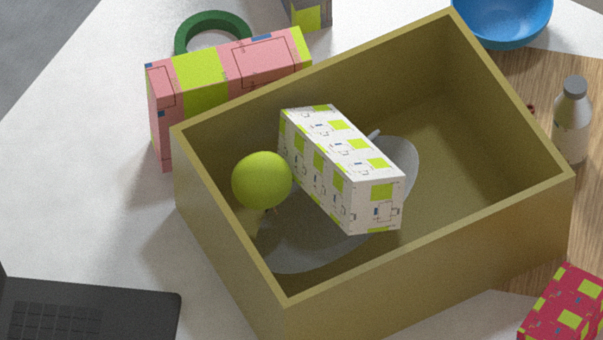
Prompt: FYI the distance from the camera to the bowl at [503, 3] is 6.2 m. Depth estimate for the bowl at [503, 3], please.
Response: You said it's 6.2 m.

